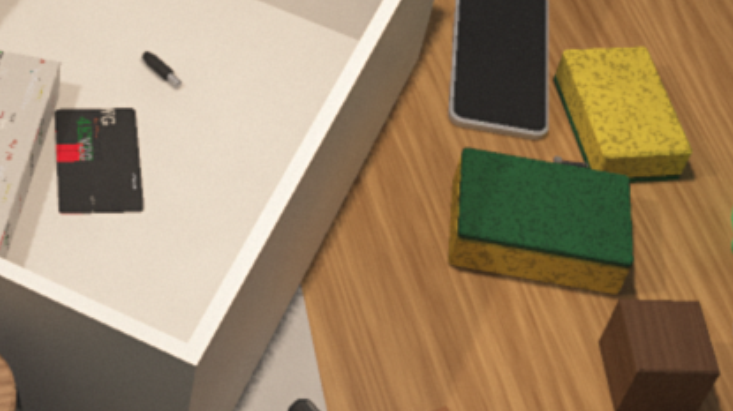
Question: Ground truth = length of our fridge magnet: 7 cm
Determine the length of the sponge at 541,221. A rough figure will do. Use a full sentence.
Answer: The longest visible dimension of the sponge at 541,221 is 11 cm.

